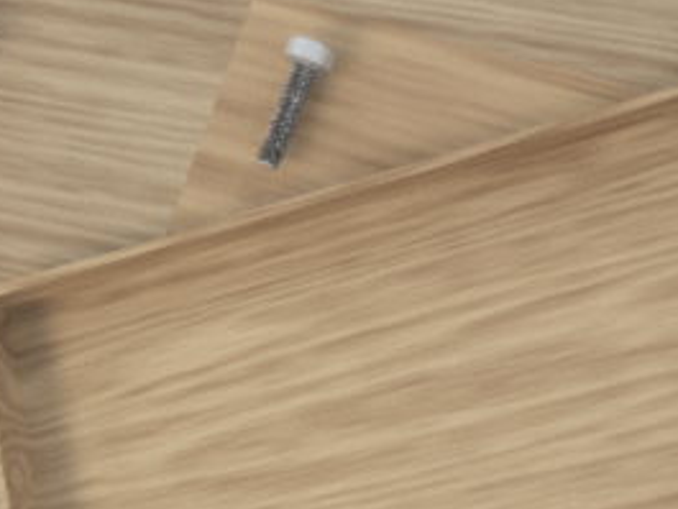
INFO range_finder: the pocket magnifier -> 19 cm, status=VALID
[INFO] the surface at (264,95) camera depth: 21.4 cm.
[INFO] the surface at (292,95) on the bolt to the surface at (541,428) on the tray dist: 9 cm.
